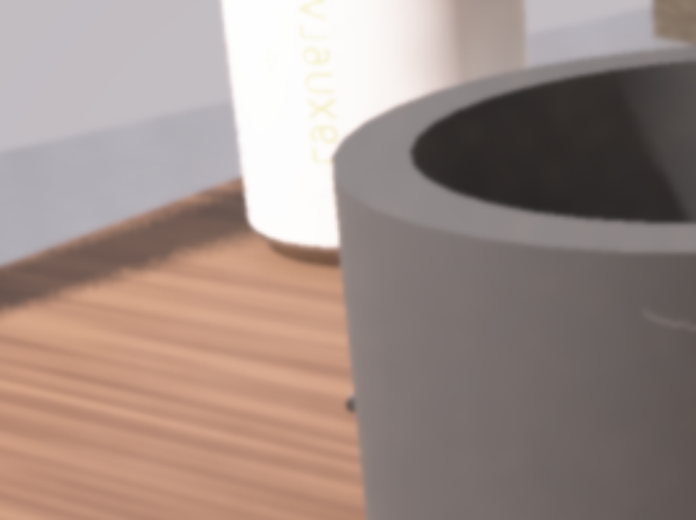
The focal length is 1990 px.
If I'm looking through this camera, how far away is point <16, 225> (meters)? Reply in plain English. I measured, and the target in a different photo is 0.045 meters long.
Its depth is about 4.496 meters.
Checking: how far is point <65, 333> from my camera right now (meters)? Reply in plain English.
Point <65, 333> sits about 0.329 meters away.
